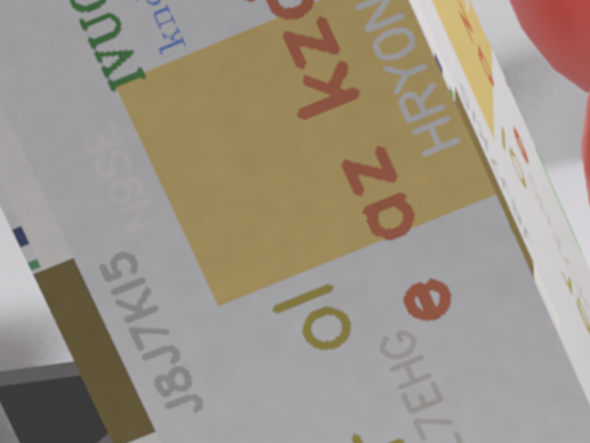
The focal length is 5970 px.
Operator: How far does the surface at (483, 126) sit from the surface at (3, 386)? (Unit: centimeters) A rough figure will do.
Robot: About 23 centimetres
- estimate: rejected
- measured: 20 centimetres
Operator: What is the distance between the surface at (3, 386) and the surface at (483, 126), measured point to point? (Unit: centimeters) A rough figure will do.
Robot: 20 centimetres
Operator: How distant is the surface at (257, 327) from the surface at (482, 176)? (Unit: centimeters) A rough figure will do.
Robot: About 3 centimetres
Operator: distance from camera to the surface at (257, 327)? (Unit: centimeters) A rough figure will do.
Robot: About 76 centimetres
